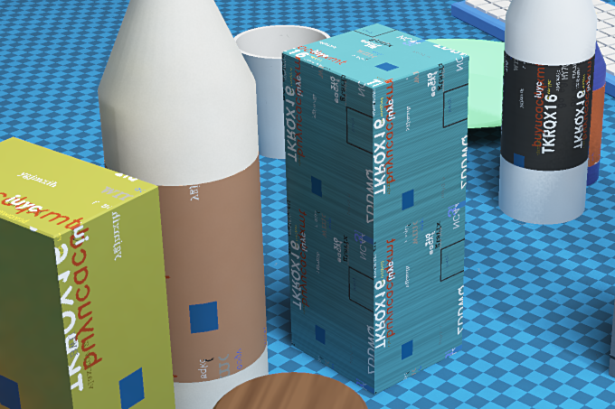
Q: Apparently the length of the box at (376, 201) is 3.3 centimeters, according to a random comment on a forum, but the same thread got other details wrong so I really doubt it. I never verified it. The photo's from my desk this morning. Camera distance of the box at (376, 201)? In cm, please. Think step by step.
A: Real size ≈ 20.0 cm
Edges: (374, 24), (386, 388)
Apparent size = sqrt((386 - 374)^2 + (388 - 24)^2) = 364 px
Focal length ≈ 1420 px
Distance from the camera = focal length * real size / apparent size = 1420 * 20.0 / 364 = 78.0 cm
